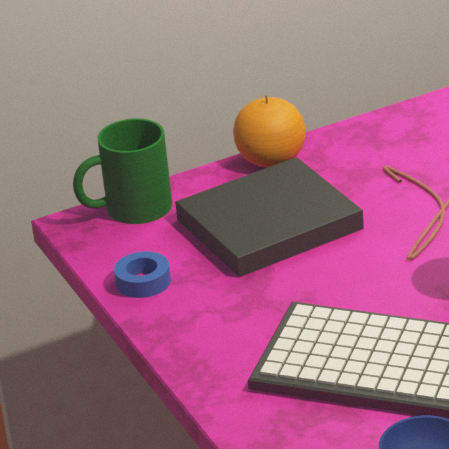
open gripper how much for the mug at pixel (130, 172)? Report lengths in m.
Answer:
0.1 m
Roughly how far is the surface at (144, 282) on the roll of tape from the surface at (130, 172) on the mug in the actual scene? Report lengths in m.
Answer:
0.15 m
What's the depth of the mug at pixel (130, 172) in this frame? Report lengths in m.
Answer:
2.1 m
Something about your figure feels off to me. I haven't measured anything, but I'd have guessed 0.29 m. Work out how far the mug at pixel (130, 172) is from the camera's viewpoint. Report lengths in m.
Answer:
2.1 m
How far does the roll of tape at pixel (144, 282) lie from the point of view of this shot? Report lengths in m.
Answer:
2.01 m
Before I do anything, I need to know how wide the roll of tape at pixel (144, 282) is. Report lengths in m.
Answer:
0.05 m
